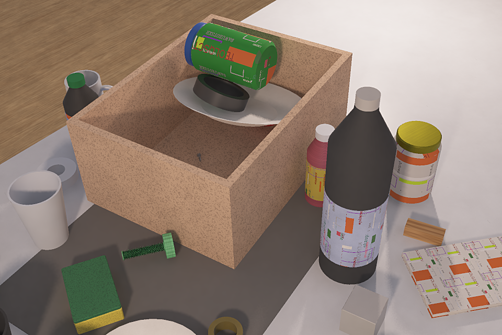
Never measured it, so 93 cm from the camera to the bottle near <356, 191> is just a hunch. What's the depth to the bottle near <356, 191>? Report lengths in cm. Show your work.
Physical size ≈ 8.5 cm
Endpoints: (324, 182), (389, 188)
Apparent size = √((389 − 324)² + (188 − 182)²) = 65 px
Focal length ≈ 620 px
Distance from the camera = focal length × physical size / apparent size = 620 × 8.5 / 65 = 81.1 cm
